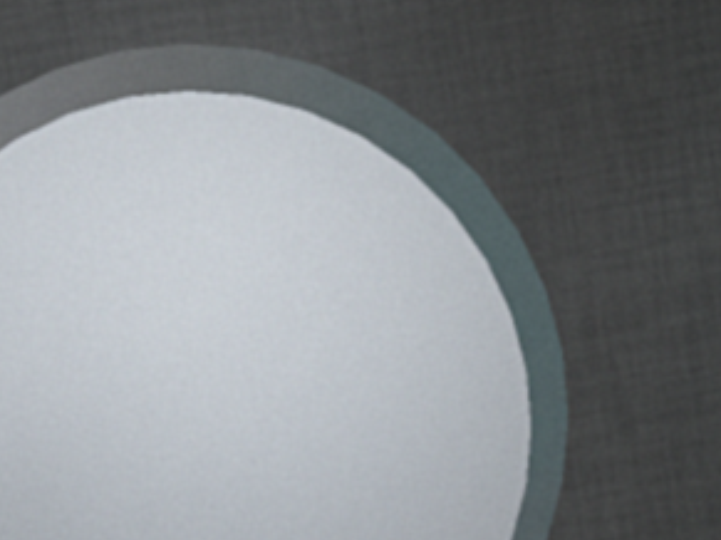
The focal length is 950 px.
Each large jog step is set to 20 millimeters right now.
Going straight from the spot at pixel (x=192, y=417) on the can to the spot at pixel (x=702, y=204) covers 171 millimeters.
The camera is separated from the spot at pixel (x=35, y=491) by 60 millimeters.
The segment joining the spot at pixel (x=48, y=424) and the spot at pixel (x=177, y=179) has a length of 18 millimeters.
